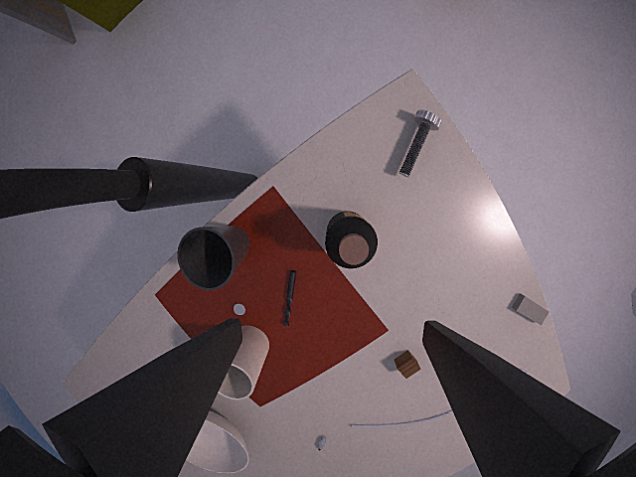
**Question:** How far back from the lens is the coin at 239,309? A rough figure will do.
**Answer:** 43 centimeters

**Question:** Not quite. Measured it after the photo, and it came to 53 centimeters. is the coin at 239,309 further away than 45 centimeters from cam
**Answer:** yep

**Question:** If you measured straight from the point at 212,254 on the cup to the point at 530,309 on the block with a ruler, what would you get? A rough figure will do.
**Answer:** 66 centimeters

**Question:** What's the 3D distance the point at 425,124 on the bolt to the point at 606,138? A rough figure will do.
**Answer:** 202 centimeters

